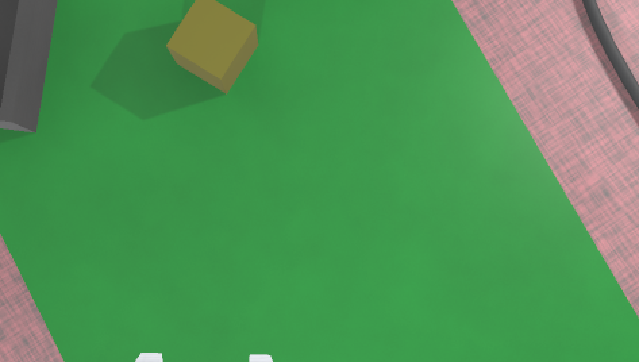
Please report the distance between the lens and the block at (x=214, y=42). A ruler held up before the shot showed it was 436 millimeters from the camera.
436 millimeters
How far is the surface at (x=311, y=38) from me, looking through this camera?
About 485 millimeters
